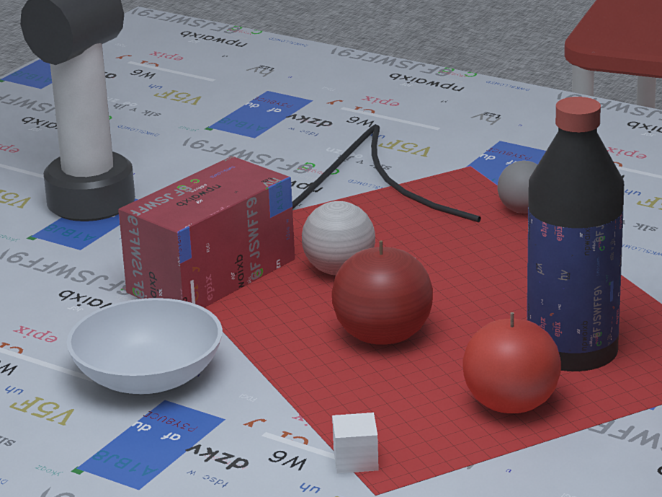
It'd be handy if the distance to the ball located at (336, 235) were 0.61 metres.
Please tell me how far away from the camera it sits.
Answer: The camera is 1.46 metres from the ball located at (336, 235).
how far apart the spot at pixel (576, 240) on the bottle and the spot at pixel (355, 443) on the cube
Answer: Straight line: 0.21 metres.
